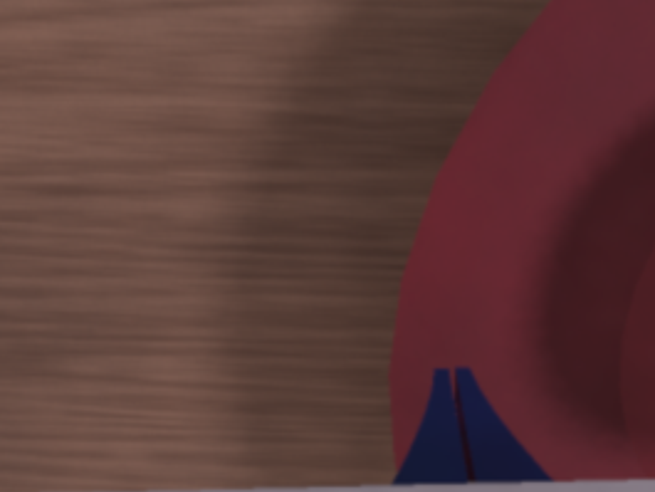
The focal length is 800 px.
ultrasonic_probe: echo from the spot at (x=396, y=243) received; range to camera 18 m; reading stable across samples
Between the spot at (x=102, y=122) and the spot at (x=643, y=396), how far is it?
13.9 cm.
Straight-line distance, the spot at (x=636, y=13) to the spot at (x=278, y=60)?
7.1 cm.
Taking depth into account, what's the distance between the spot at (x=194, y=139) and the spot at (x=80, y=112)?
2.5 cm.
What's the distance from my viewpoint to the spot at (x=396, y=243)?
Roughly 18.1 cm. The 18 m figure must have the wrong number or unit.
